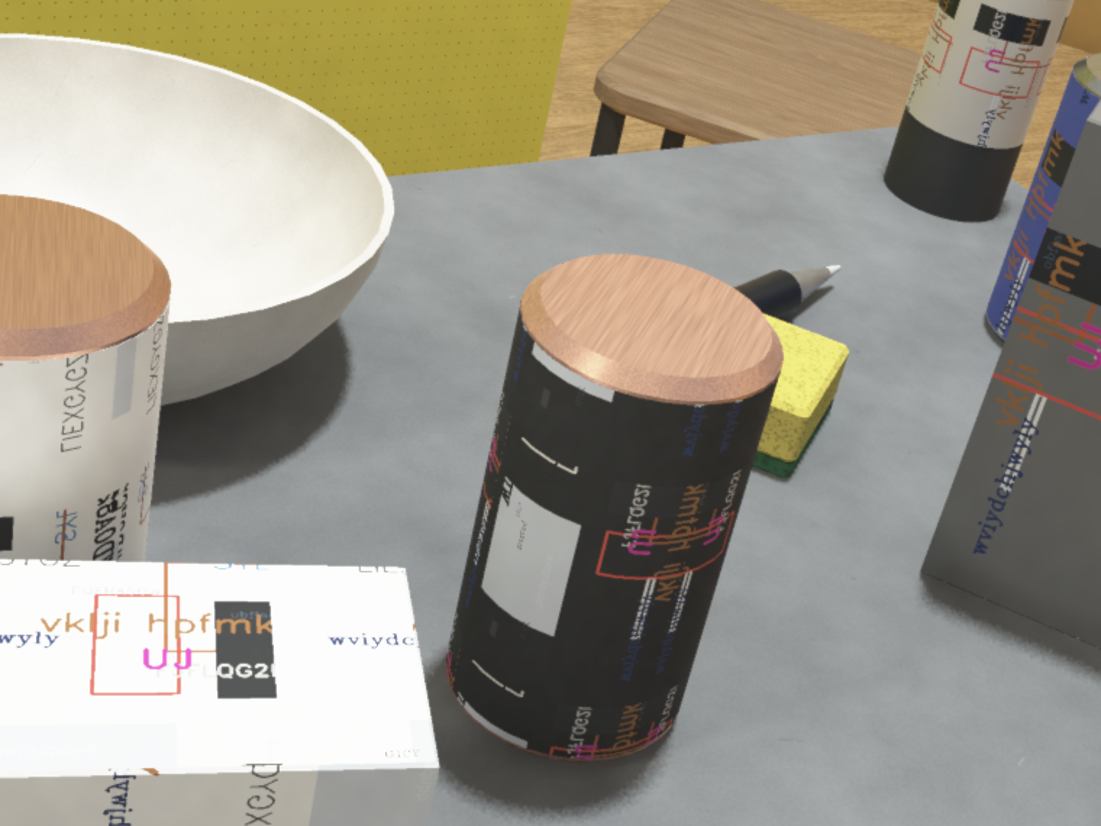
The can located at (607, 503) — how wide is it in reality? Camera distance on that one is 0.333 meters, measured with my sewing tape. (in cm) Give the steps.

Depth = 33.3 cm (your figure)
Opposite edges: (485, 474), (727, 543)
Size in pixels = √((727 − 485)² + (543 − 474)²) = 252 px
Focal length ≈ 1750 px
Real size = depth × size in pixels ÷ focal length = 33.3 × 252 ÷ 1750 = 4.8 cm
